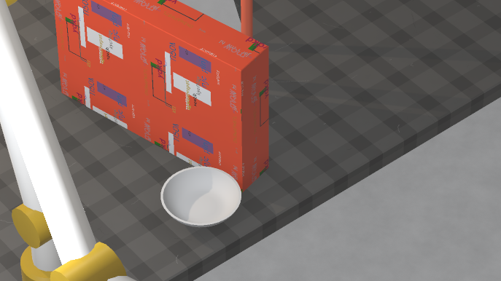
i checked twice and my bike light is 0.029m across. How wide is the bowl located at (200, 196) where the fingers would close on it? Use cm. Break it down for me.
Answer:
Depth ≈ 260.9 cm
Endpoints: (160, 196), (241, 196)
Apparent size = 241 - 160 = 81 px
Focal length ≈ 2140 px
Real size = depth · apparent size / focal length = 260.9 · 81 / 2140 = 9.9 cm
